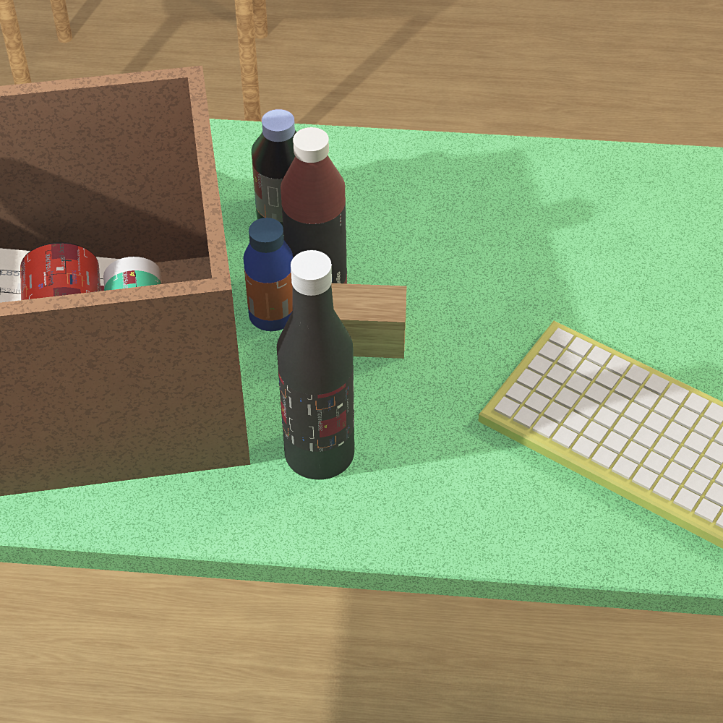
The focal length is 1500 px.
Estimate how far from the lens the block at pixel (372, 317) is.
1313 millimeters
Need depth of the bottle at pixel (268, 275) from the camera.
1312 millimeters
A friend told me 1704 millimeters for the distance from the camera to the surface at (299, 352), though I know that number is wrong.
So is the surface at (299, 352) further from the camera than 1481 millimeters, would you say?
no
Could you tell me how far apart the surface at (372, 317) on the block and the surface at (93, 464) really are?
272 millimeters
